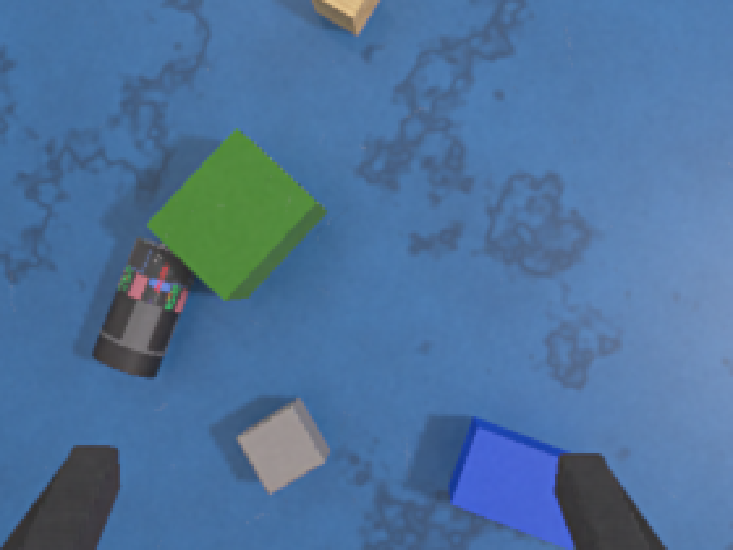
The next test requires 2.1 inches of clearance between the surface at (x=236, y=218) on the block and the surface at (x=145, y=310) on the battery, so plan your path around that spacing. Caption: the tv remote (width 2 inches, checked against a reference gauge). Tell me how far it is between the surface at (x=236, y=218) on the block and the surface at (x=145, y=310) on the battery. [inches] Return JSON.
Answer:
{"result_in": 2.7}
